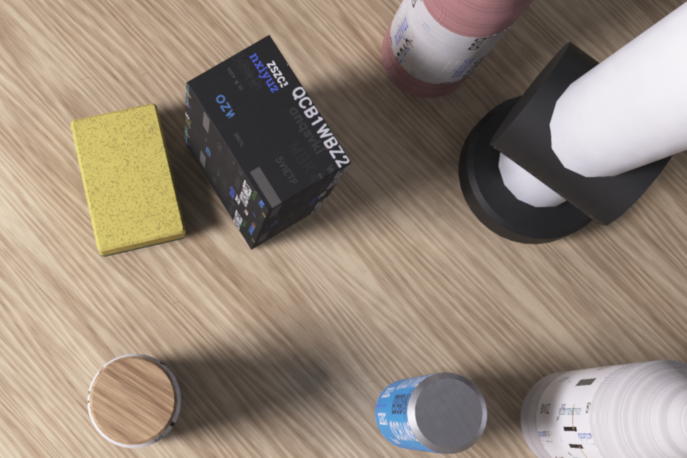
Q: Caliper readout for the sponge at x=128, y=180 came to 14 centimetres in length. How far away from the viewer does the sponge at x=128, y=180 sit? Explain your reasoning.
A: Actual size: about 14.0 cm (as stated)
Edges: (113, 112), (143, 248)
Apparent size = sqrt((143 - 113)^2 + (248 - 112)^2) = 139 px
Focal length: about 1140 px
Distance = focal length * actual size / apparent size = 1140 * 14.0 / 139 = 114.8 cm
